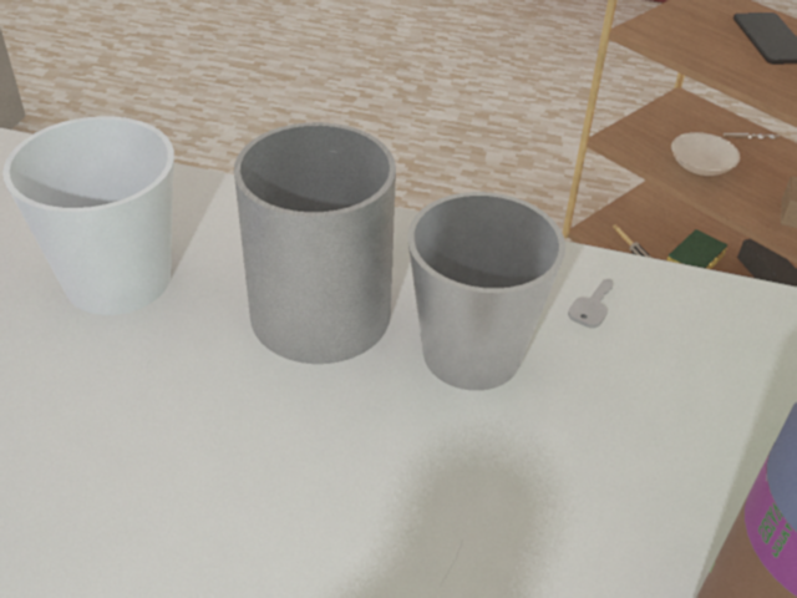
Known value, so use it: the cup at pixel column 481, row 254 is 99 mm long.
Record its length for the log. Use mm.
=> 99 millimetres
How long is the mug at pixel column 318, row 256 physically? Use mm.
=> 125 millimetres
